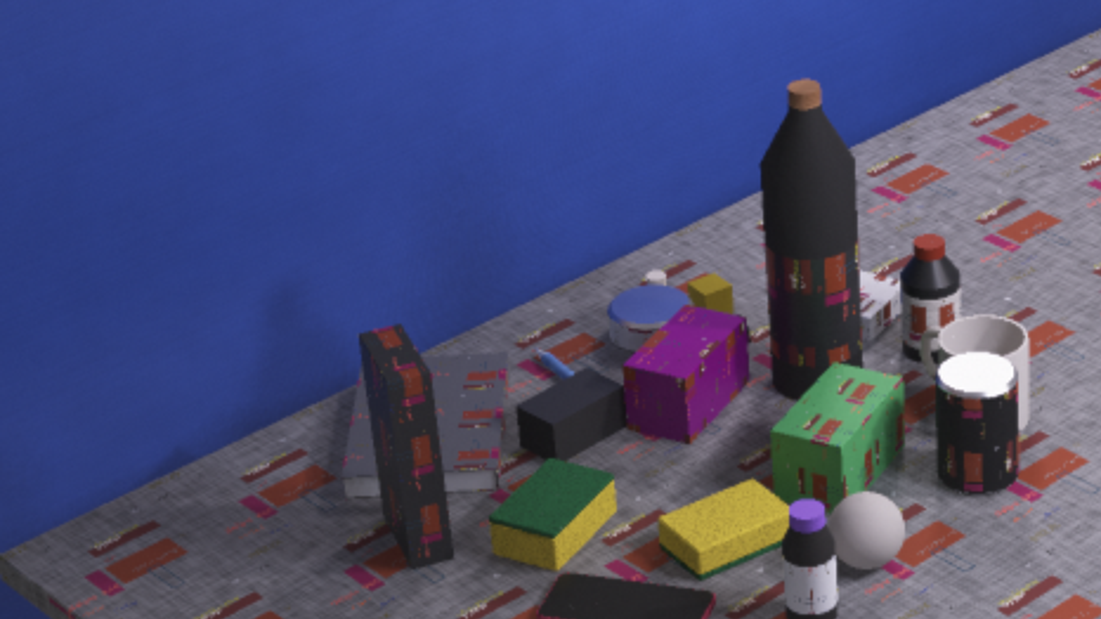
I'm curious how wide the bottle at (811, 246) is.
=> 0.09 meters
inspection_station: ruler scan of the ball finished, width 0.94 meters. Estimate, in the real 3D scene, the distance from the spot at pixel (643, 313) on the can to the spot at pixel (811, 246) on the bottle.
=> 0.25 meters
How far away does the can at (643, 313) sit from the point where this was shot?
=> 2.85 meters
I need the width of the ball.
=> Roughly 0.06 meters. The 0.94 meters figure must have the wrong number or unit.
